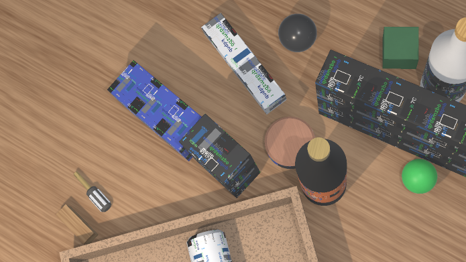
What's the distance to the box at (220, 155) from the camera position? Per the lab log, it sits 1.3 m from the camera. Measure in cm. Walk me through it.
Distance ≈ 130.0 cm (your figure)
There's nothing to calculate: the depth is 130.0 cm.
